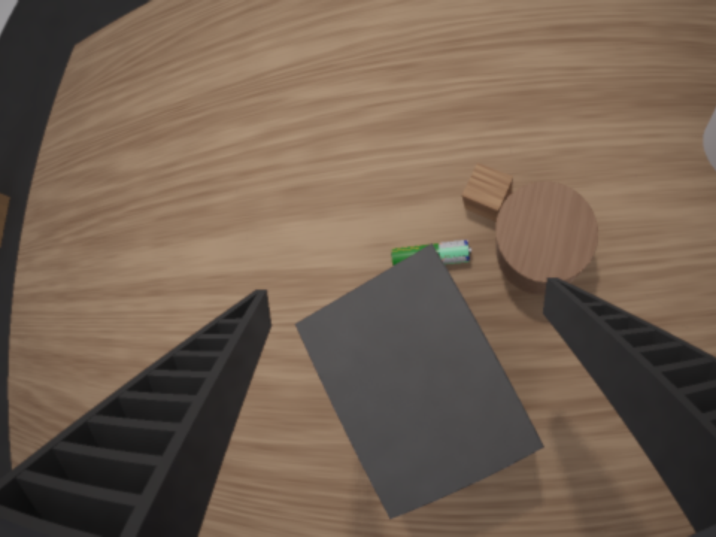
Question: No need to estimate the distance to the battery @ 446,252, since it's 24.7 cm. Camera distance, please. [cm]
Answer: 24.7 cm

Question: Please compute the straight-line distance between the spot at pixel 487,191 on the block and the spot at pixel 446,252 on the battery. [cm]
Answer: ~4.3 cm

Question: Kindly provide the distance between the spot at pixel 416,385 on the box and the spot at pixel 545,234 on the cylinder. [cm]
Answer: ~10.3 cm

